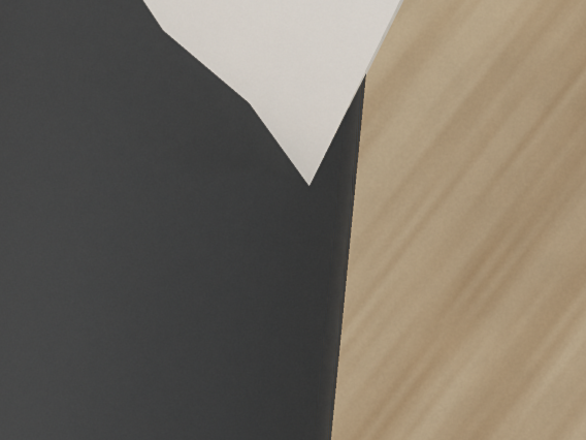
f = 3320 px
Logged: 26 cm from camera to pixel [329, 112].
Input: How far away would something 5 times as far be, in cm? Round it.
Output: That comes to 130 cm.
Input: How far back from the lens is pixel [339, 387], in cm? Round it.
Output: That's 57 cm.
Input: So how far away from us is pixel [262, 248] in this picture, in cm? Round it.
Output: 27 cm.
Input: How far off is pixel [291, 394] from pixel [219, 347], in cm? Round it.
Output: Straight line: 1 cm.
